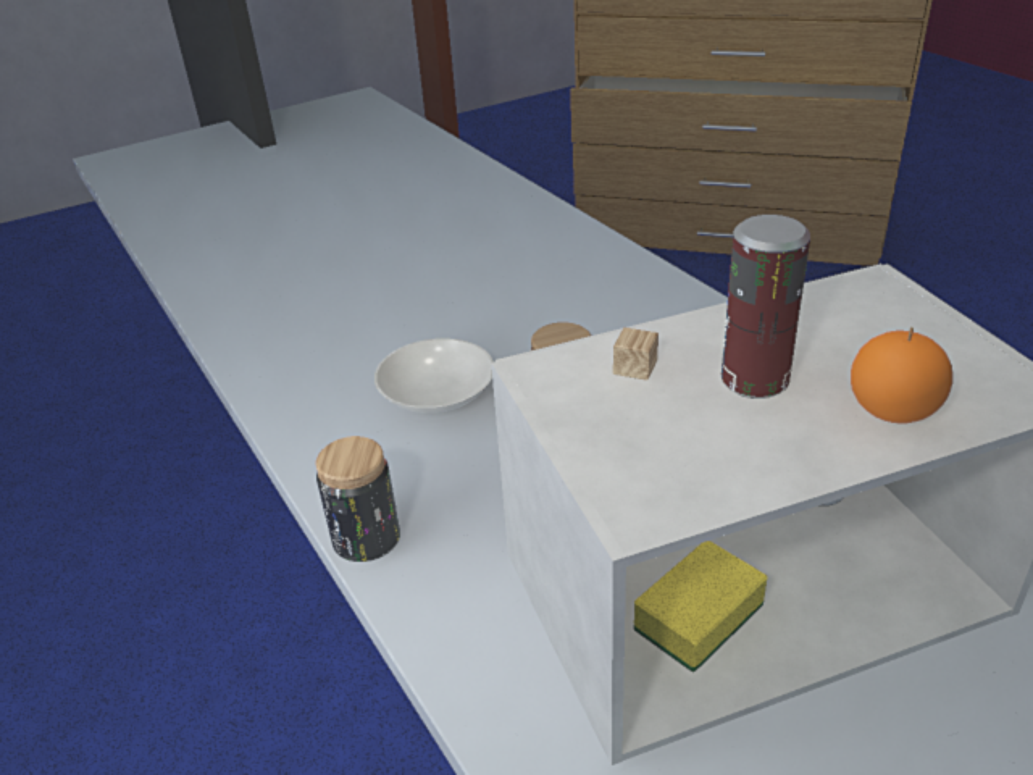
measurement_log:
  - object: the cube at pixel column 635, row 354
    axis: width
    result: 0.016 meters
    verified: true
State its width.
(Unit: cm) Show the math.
Actual size = 1.6 cm (your figure)
Answer: 1.6 cm
